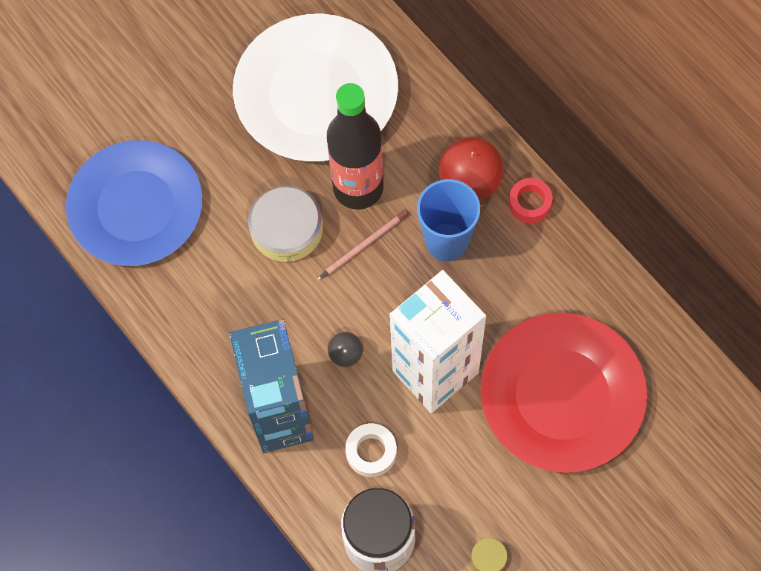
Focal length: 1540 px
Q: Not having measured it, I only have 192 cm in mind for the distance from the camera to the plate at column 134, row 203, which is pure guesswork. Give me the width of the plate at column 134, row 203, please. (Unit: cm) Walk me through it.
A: Distance ≈ 180.7 cm
Opposite edges: (66, 203), (201, 203)
Size in the image = 201 − 66 = 135 px
Actual size = distance × size in the image ÷ focal length = 180.7 × 135 ÷ 1540 = 15.8 cm
